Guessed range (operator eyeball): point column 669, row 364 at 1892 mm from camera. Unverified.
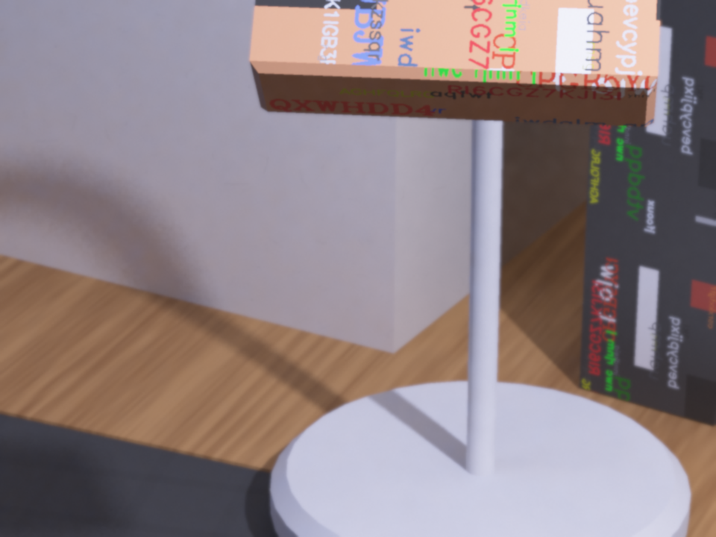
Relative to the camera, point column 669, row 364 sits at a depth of 925 mm.
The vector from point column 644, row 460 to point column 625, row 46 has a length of 277 mm.
